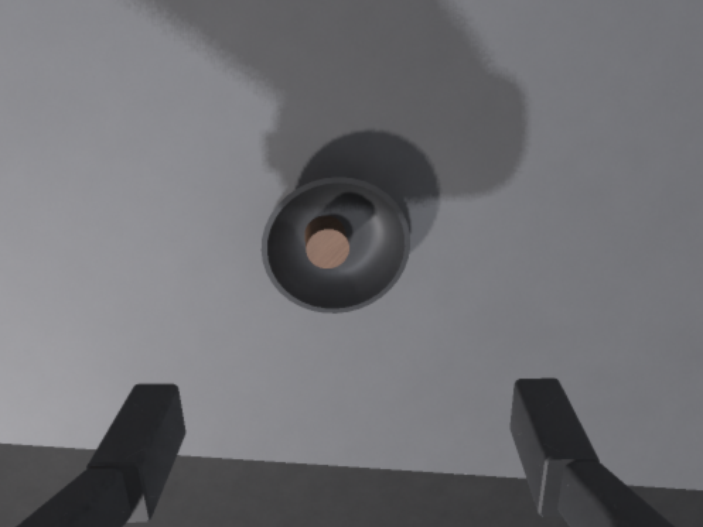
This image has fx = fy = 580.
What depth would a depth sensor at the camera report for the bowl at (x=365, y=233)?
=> 13 inches
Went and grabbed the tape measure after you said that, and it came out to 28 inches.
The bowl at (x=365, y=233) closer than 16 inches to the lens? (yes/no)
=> no
